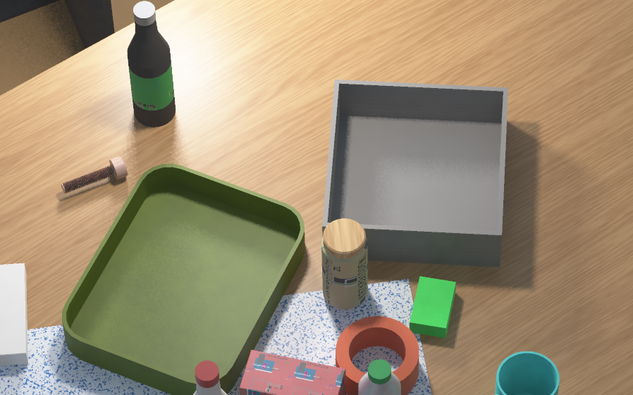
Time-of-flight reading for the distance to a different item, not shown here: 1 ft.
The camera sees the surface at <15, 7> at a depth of 16.9 ft.
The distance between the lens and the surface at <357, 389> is 12.6 ft.
